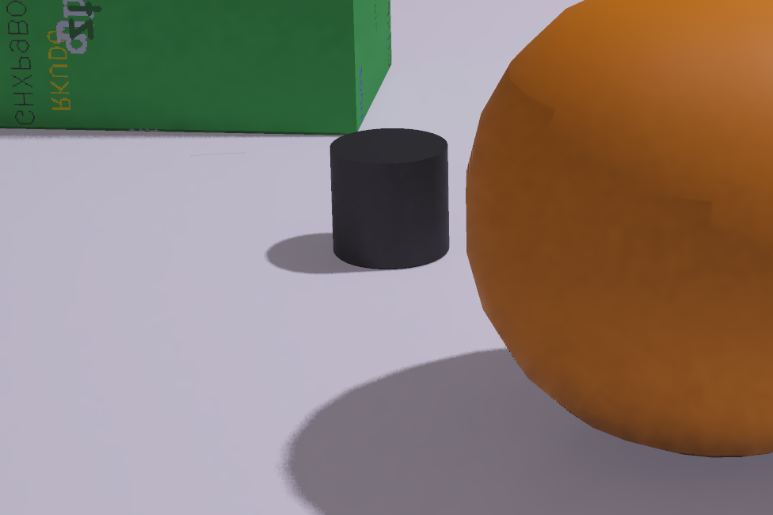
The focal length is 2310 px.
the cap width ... 0.8 inches.
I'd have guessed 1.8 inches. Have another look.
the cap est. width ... 0.8 inches.
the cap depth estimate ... 16.6 inches.
